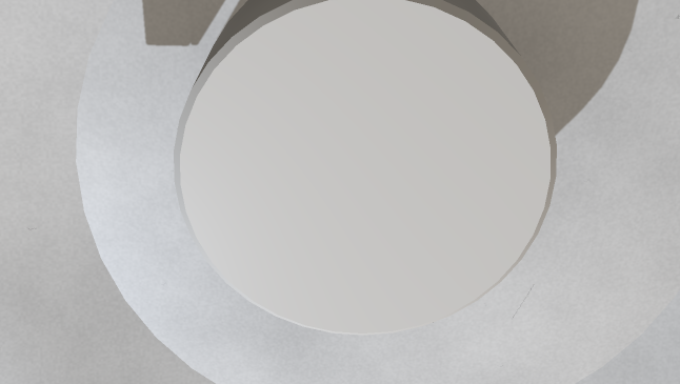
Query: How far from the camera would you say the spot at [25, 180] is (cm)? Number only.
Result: 16
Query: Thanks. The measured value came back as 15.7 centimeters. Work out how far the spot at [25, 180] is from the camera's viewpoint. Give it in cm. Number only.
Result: 15.7
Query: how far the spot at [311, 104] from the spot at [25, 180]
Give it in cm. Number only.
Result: 6.7
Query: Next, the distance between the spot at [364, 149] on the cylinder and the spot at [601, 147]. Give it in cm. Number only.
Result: 5.6
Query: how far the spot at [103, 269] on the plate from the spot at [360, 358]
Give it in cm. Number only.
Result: 6
